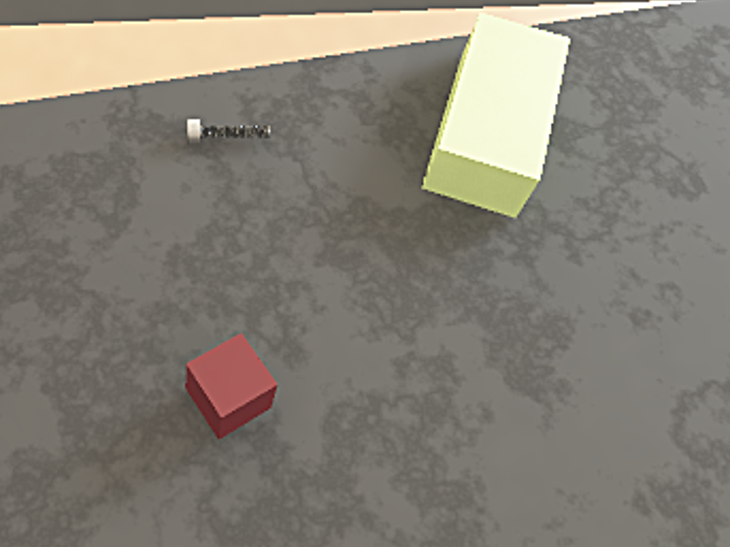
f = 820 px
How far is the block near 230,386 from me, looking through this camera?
~0.29 meters.

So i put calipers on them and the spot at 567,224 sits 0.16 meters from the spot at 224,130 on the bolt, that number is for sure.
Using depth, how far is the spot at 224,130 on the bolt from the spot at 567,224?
0.16 meters.

